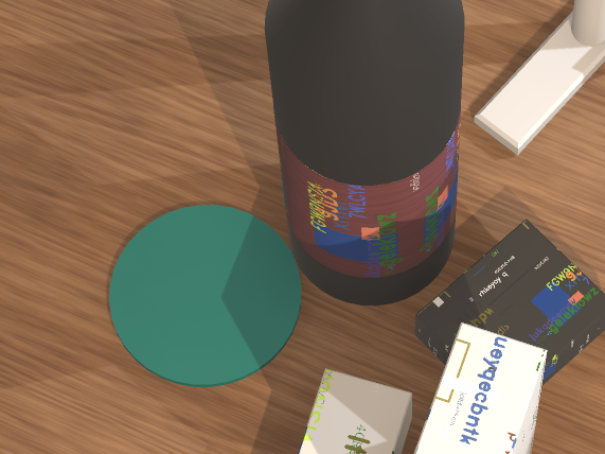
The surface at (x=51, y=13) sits 133 centimeters from the camera.
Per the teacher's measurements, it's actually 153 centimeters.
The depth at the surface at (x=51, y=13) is 153 centimeters.
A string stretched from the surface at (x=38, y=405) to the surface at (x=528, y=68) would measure 36.5 centimeters.
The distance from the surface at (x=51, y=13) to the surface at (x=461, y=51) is 39.8 centimeters.
